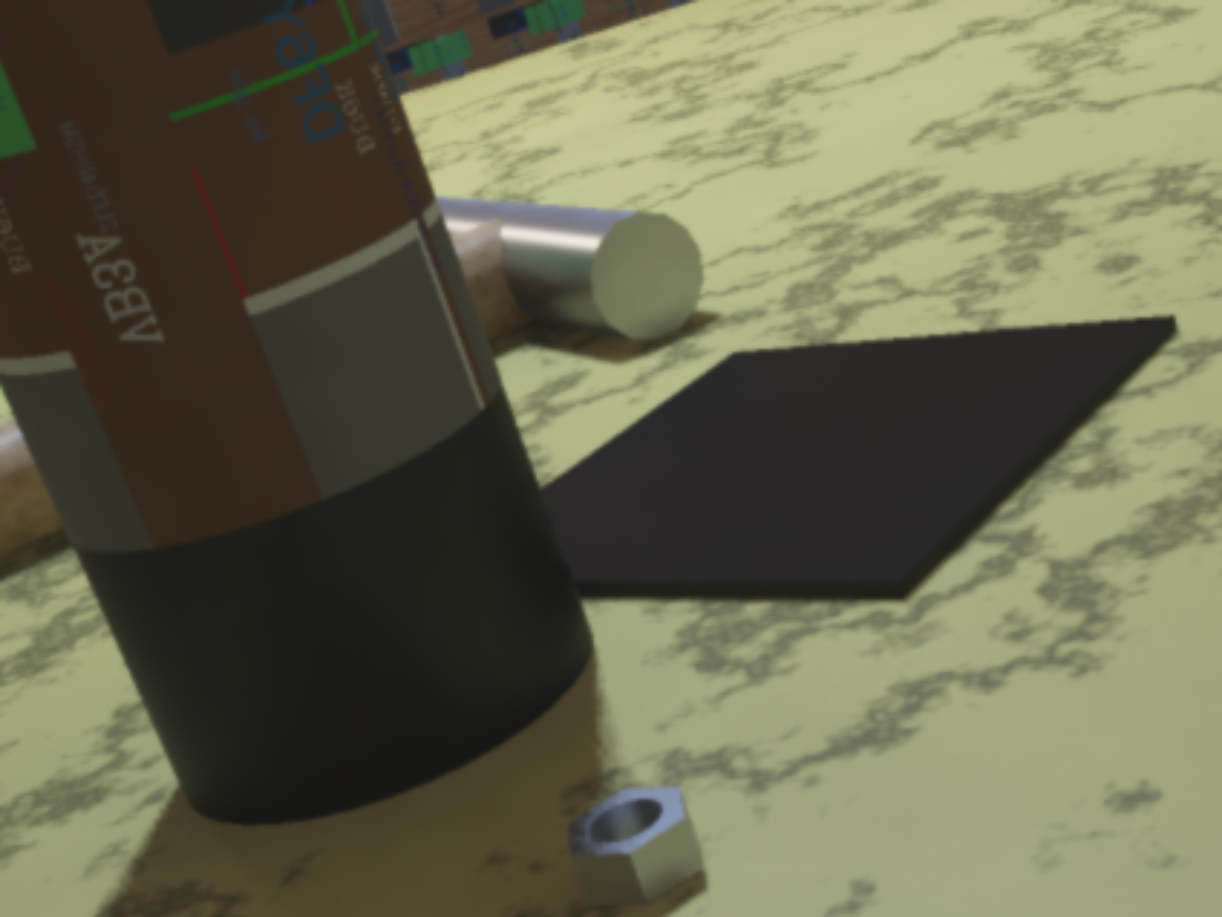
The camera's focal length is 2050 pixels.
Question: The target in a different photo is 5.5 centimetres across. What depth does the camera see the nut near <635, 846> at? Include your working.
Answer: Real span ≈ 1.3 cm
Edge pixels: (575, 867), (692, 828)
Span in the image = √((692 − 575)² + (867 − 828)²) = 123 px
Depth = focal length × real span / span in the image = 2050 × 1.3 / 123 = 21.7 cm
